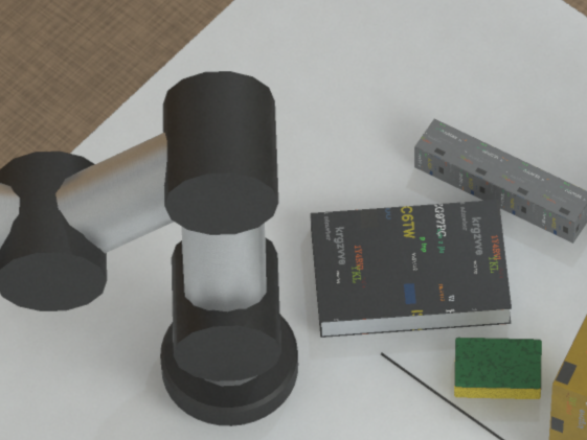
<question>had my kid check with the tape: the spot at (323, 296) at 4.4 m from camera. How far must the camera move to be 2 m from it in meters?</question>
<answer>Going by the figure you gave, it's 2.4 m.</answer>
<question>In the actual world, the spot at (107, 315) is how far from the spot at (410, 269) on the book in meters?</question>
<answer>It comes to 0.32 m.</answer>
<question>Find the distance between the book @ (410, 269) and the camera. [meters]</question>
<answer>It's 4.42 m away.</answer>
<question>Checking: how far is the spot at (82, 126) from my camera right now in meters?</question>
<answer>It's 5.39 m away.</answer>
